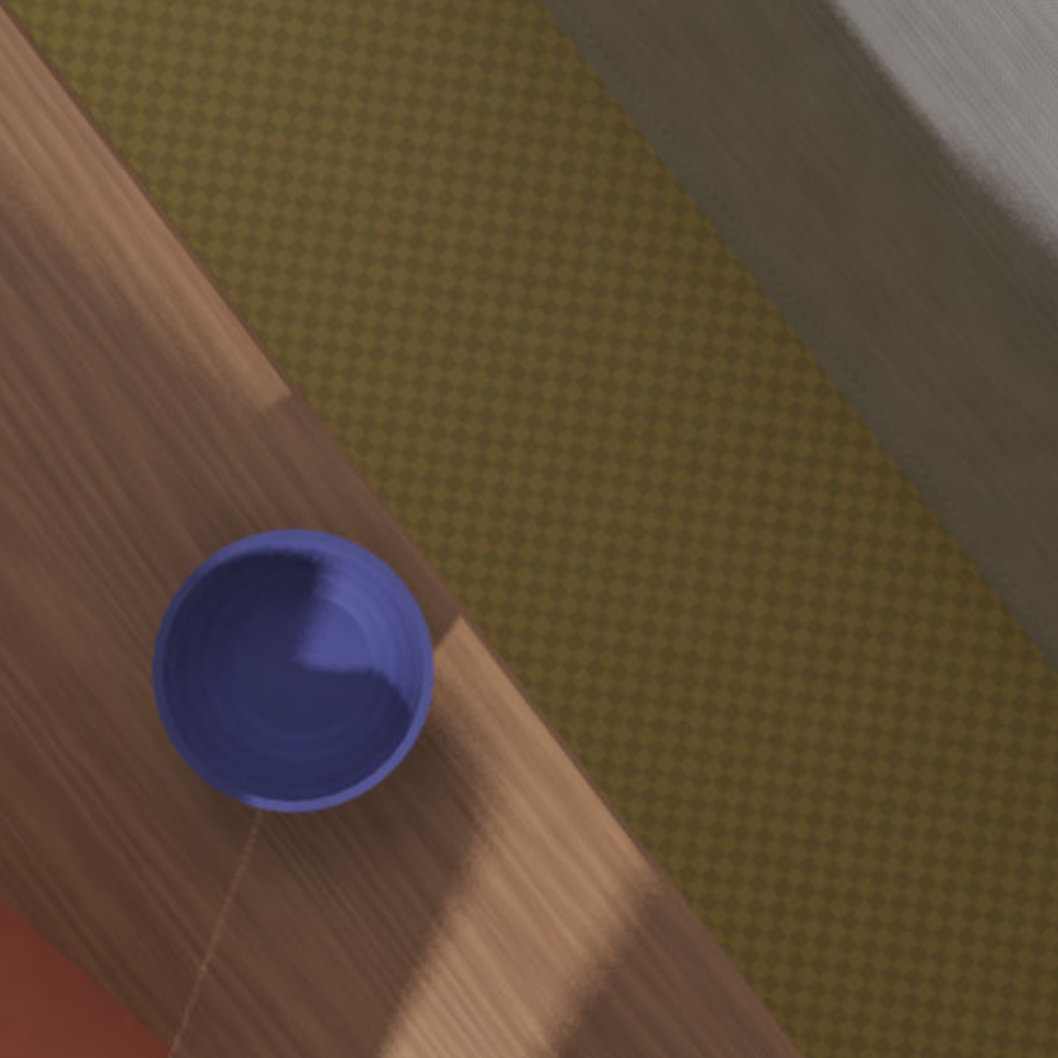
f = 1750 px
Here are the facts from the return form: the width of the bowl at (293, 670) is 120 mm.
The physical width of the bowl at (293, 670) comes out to 120 mm.
